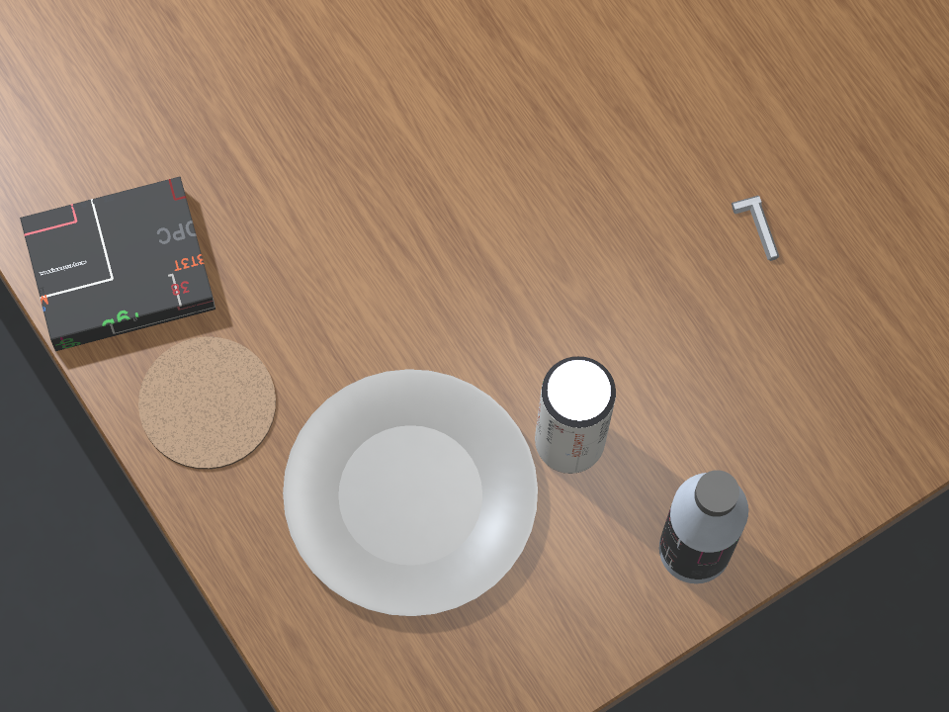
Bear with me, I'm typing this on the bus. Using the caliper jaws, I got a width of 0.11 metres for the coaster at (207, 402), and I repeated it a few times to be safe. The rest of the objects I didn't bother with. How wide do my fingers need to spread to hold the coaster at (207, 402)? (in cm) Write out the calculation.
Actual size ~ 11.0 cm (given)
Answer: 11.0 cm
